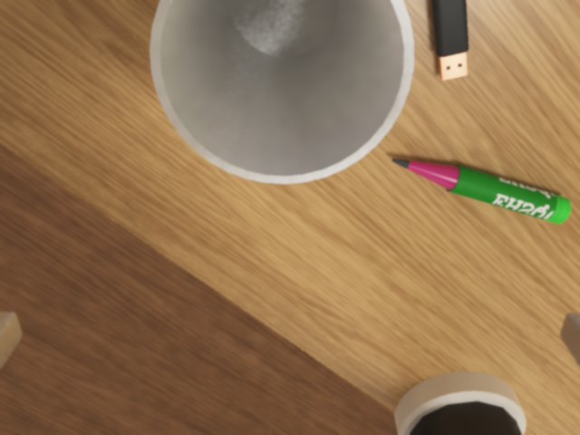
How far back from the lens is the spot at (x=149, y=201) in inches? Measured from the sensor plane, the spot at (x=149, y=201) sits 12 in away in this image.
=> 12 in
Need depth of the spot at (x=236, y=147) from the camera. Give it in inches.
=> 7.5 in
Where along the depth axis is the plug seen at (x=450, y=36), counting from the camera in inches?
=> 9.6 in
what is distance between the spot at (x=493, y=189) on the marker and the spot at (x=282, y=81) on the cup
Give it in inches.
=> 5 in
